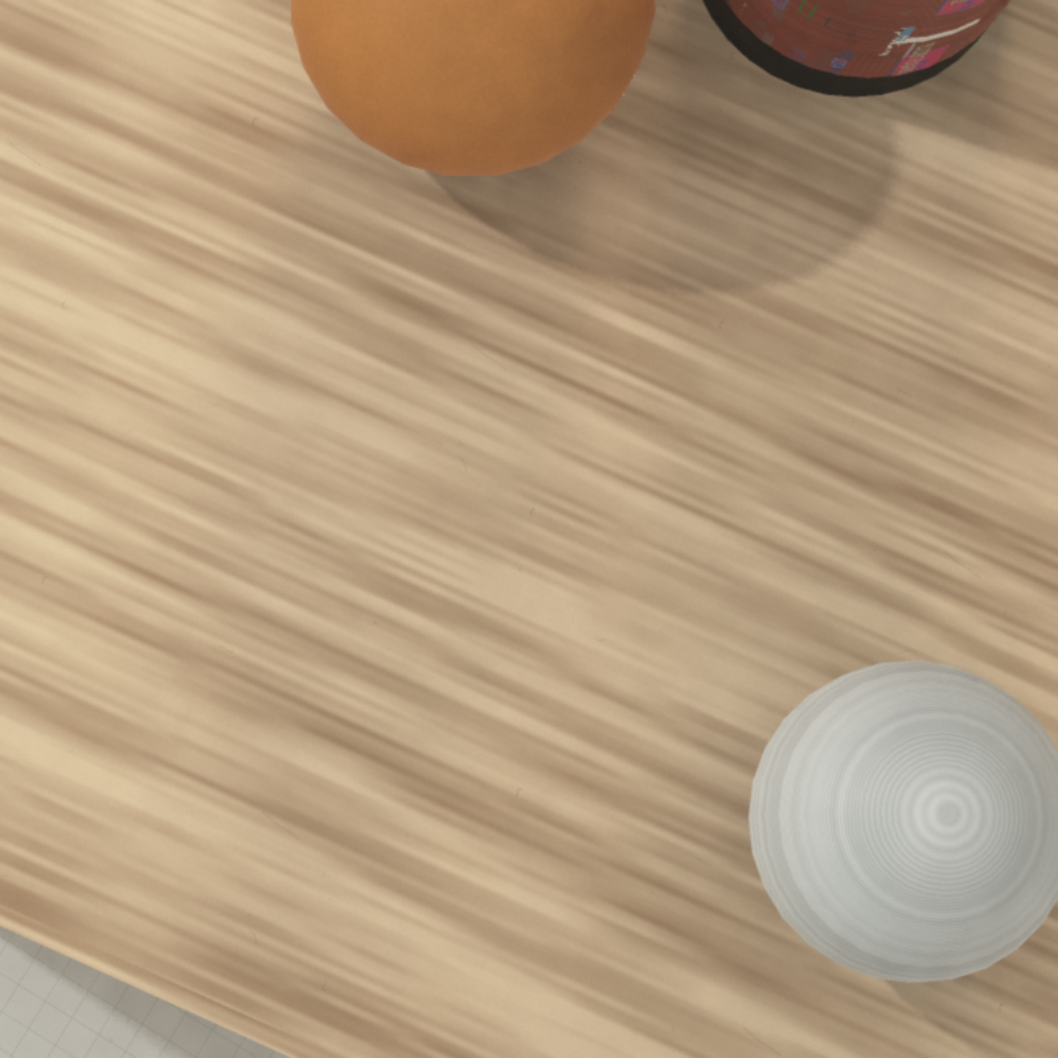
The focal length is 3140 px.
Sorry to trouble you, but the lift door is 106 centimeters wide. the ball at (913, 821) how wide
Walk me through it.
Depth ≈ 59.5 cm
Edge pixels: (796, 706), (1026, 936)
Apparent size = √((1026 − 796)² + (936 − 706)²) = 325 px
Actual size = depth × apparent size / focal length = 59.5 × 325 / 3140 = 6.2 cm
